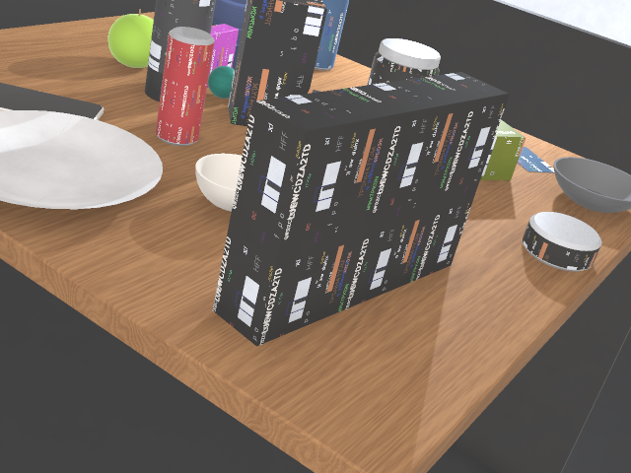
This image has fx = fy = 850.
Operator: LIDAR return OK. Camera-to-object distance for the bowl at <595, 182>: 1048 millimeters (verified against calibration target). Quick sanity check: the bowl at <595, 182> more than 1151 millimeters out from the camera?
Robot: no
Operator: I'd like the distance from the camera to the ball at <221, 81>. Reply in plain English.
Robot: The camera is 1027 millimeters from the ball at <221, 81>.
